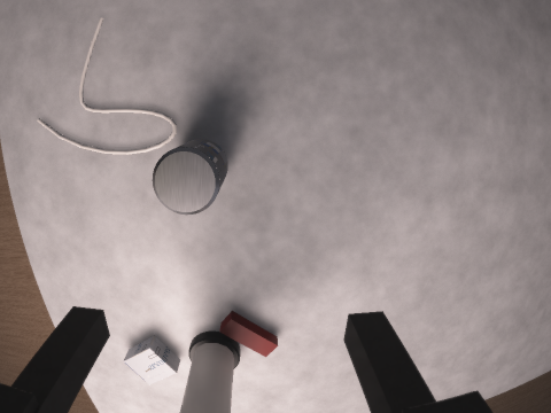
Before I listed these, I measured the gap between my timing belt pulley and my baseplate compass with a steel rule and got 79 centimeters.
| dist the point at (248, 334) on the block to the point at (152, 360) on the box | 17.9 centimeters |
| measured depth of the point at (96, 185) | 43.2 centimeters |
